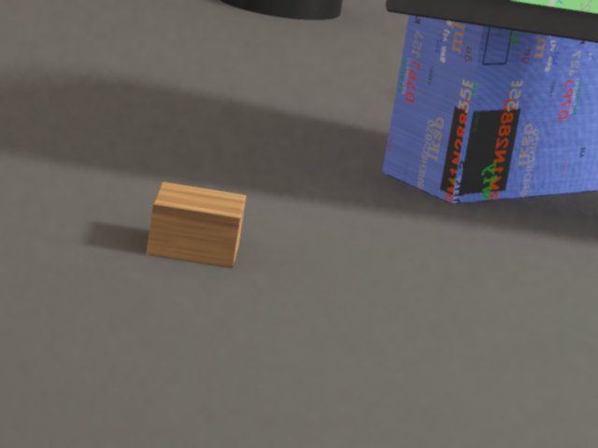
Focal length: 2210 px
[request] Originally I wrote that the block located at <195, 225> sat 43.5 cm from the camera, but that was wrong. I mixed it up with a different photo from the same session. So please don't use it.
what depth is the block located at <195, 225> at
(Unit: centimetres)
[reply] The block located at <195, 225> sits about 80 cm away.
